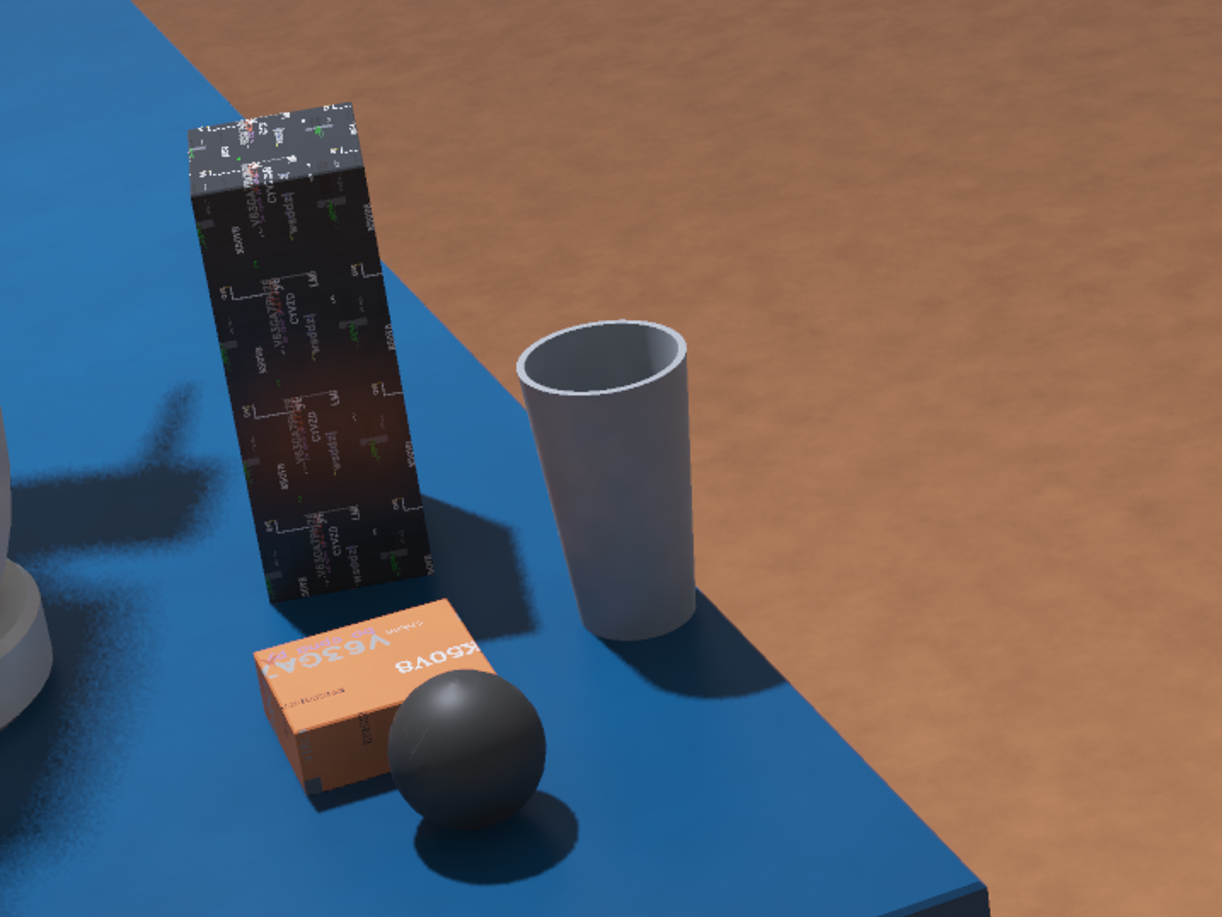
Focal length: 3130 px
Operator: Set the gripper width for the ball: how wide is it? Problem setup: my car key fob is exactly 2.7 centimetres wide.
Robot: 5.5 centimetres
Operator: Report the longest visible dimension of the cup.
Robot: 12.4 centimetres
